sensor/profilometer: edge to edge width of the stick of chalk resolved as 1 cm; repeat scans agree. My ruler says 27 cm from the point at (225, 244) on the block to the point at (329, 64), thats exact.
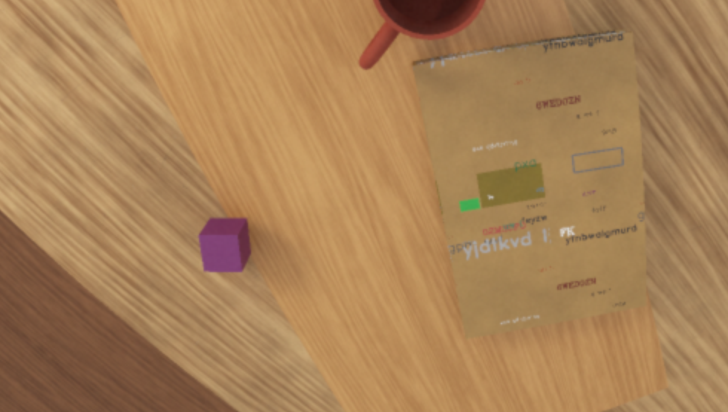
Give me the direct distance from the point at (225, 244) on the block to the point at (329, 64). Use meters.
0.27 meters
